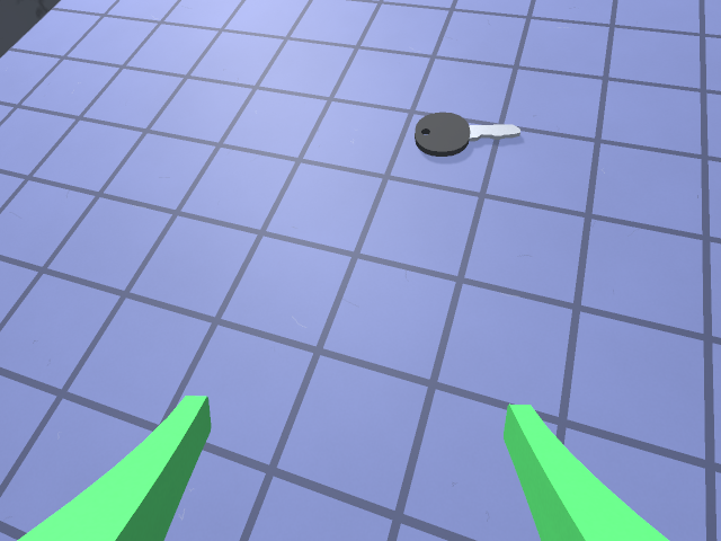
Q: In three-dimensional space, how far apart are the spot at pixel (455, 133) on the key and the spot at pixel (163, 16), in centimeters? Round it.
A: Close to 20 cm.
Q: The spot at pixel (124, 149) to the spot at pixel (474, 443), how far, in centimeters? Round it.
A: That's roughly 21 cm.
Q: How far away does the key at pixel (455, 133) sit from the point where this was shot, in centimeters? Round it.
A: Estimated at 21 cm.
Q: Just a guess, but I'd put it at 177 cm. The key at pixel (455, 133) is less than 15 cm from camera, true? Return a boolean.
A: false
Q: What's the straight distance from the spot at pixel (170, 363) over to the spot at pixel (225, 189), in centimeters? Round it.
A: I get 8 cm.
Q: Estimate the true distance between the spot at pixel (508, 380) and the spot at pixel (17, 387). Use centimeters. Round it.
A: Roughly 17 cm.
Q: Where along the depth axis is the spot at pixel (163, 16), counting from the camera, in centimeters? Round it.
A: Estimated at 29 cm.
